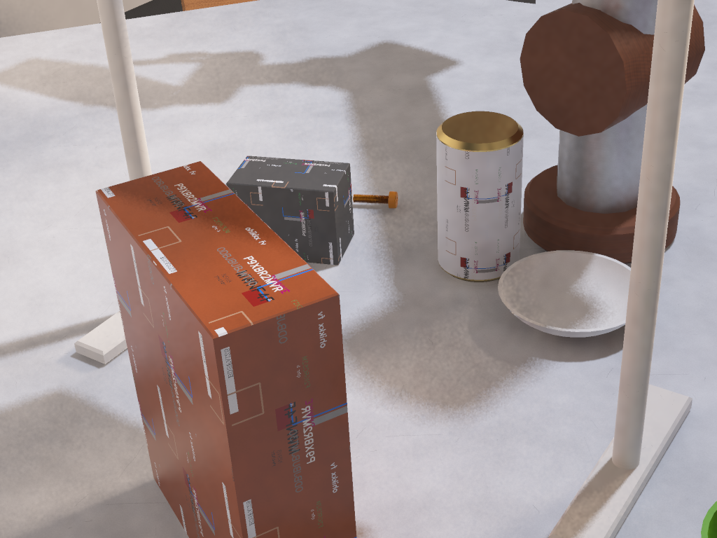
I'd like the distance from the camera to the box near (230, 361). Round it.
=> Around 0.47 m.
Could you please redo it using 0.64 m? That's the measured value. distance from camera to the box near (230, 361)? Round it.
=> Using the given value, 0.64 m.
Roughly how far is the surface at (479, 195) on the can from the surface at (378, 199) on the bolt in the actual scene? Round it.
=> 0.23 m
